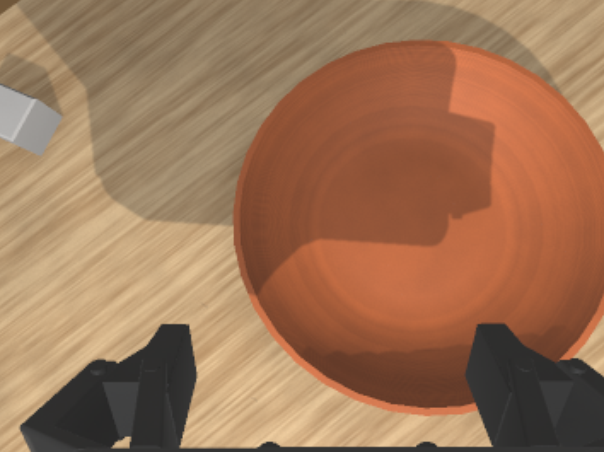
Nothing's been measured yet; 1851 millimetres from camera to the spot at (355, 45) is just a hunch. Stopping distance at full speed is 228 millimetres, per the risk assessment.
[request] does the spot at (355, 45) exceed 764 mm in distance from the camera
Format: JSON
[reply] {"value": false}
